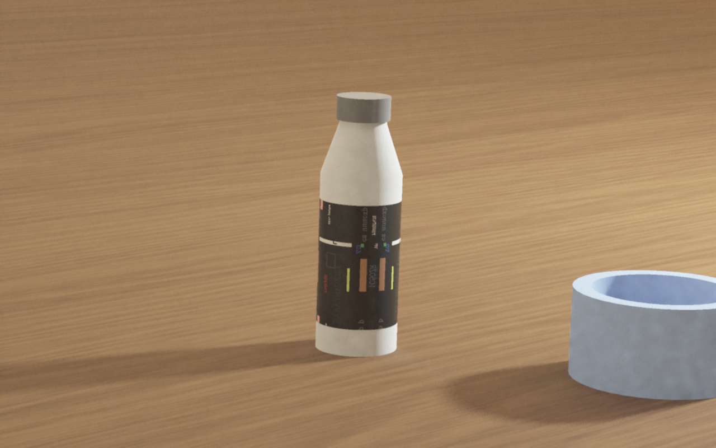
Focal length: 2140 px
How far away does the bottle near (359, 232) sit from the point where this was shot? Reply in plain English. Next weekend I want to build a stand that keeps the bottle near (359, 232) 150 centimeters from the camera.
The camera is separated from the bottle near (359, 232) by 116.6 centimeters.

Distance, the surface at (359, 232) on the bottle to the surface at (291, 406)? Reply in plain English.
Measured point to point, the surface at (359, 232) on the bottle and the surface at (291, 406) are 13 centimeters apart.

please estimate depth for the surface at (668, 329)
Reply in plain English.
The surface at (668, 329) is at a depth of 110.5 centimeters.

